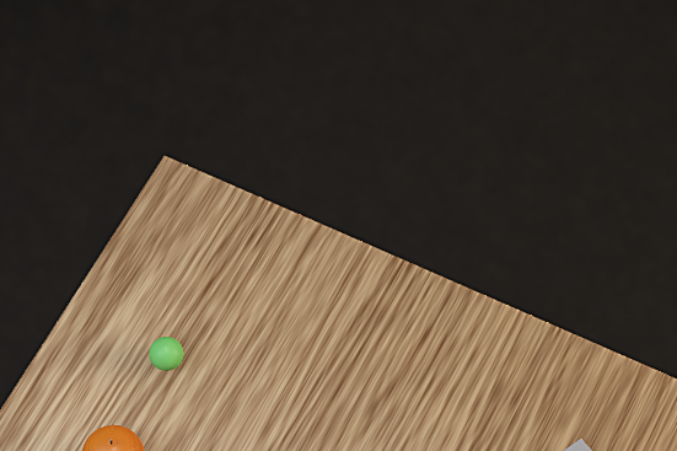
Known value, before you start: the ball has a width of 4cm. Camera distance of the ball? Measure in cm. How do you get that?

Actual span = 4.0 cm (your figure)
Edge pixels: (149, 353), (182, 353)
Span in the image = 182 - 149 = 33 px
Focal length: about 2370 px
Depth = focal length * actual span / span in the image = 2370 * 4.0 / 33 = 287.3 cm
